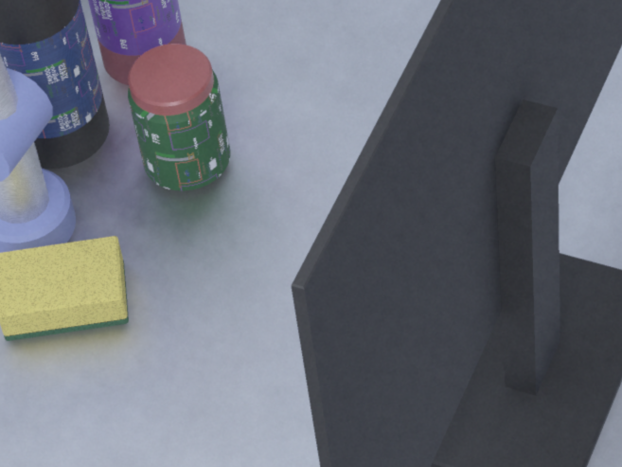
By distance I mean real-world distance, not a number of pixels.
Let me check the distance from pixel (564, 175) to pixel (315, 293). 0.7 m.
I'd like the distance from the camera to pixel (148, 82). 1.8 m.
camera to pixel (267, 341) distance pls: 1.8 m.
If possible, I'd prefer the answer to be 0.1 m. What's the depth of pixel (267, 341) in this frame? 1.8 m.
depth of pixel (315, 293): 1.2 m.
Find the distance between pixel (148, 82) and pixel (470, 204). 0.4 m.
